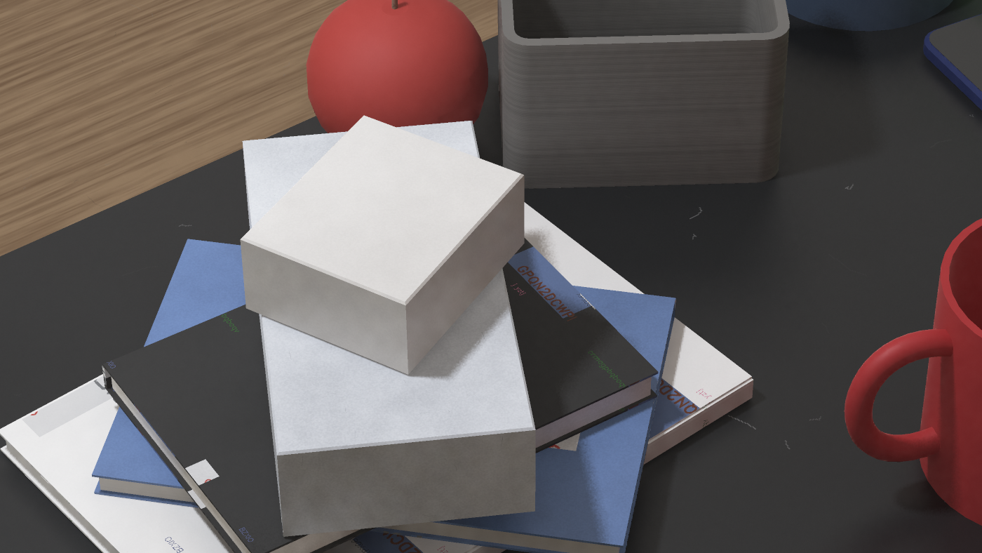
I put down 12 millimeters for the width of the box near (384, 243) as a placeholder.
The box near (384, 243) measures 80 millimeters across.
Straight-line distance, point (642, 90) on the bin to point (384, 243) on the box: 199 millimeters.
